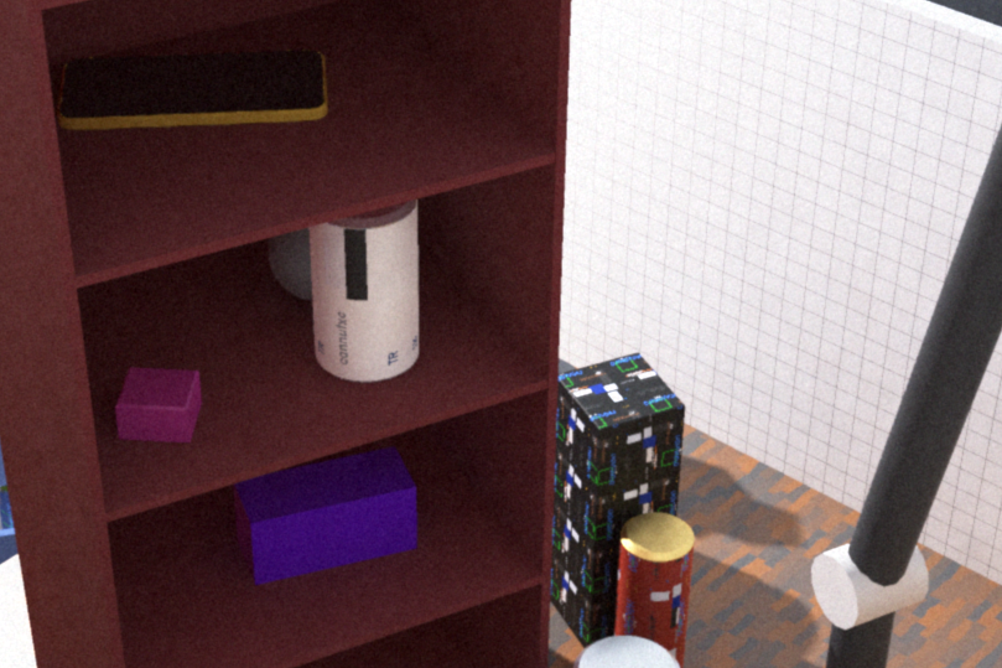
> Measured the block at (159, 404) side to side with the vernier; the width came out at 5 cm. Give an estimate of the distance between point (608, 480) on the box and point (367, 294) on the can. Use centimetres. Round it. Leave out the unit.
31
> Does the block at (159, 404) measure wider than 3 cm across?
yep
